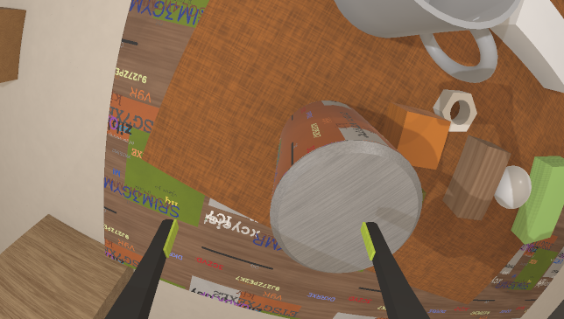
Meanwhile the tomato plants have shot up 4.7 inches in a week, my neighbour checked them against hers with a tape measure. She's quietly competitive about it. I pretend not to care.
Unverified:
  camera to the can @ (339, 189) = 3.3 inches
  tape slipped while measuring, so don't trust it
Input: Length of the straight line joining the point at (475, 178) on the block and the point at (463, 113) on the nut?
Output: That's roughly 2.2 inches.
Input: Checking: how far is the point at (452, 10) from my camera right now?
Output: Roughly 5.4 inches from the viewpoint.
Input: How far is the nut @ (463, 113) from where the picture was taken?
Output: 8 inches or so.
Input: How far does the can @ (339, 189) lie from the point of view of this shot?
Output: 4.6 inches.
